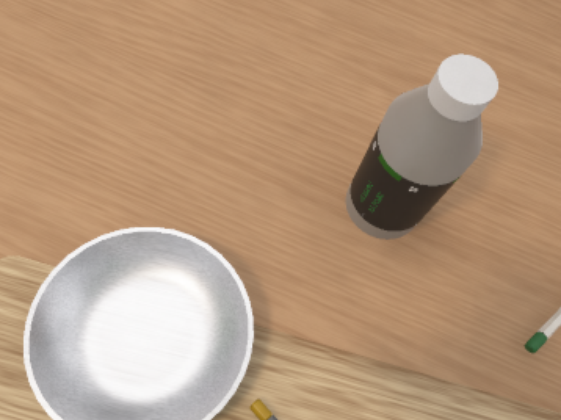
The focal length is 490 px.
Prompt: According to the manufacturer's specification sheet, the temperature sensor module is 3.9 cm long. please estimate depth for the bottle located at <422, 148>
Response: The bottle located at <422, 148> sits 26.1 cm from the camera.

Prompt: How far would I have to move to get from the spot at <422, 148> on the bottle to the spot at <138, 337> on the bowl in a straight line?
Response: The segment joining the spot at <422, 148> on the bottle and the spot at <138, 337> on the bowl has a length of 20.1 cm.

